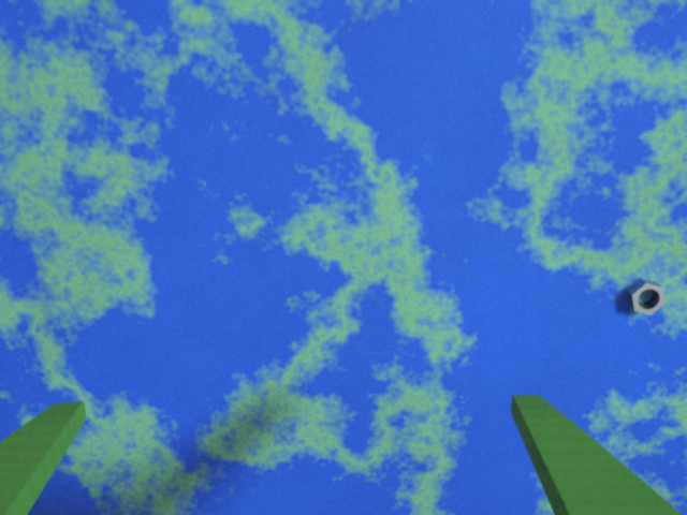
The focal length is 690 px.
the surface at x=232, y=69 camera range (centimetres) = 19.7
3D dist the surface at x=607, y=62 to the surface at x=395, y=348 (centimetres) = 10.7
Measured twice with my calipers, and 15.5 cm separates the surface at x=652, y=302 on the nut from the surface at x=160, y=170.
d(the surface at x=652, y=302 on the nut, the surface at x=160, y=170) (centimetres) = 15.5
